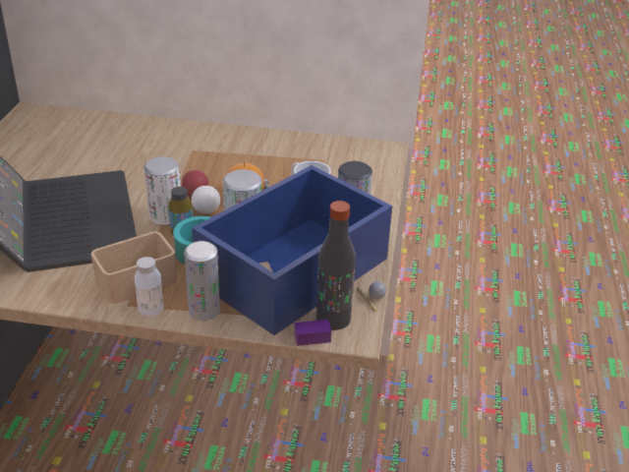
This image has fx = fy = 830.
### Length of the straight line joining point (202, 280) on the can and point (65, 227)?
0.39 m.

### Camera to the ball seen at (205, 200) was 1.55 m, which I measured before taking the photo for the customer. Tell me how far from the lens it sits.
1.55 m.

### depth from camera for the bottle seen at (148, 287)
1.31 m.

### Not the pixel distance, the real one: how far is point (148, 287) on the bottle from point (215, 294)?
0.11 m.

